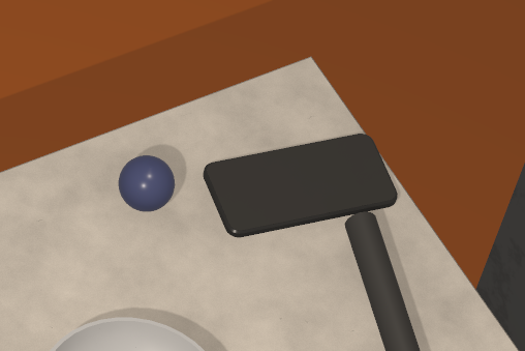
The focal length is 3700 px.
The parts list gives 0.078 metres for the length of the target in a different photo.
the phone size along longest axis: 0.14 metres.
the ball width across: 0.04 metres.
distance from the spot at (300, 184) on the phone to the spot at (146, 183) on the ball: 0.13 metres.
